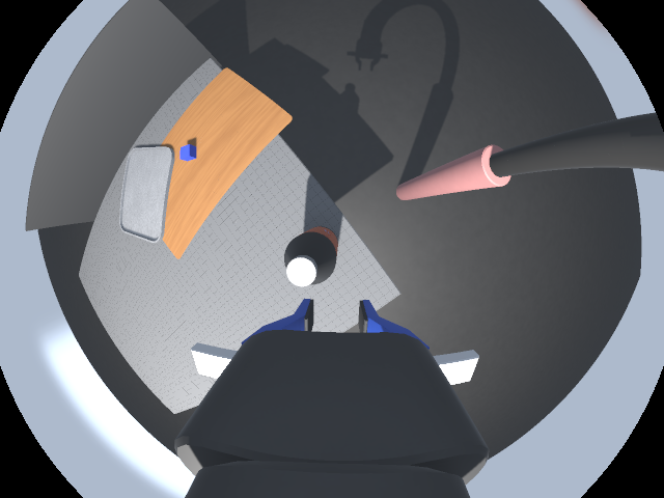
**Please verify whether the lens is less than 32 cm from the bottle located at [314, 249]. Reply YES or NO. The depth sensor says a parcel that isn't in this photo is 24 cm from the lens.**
YES

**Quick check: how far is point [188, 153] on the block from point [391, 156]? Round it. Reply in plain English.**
Around 97 cm, point to point.

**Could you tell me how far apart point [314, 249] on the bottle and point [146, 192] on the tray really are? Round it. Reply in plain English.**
About 49 cm, straight-line.

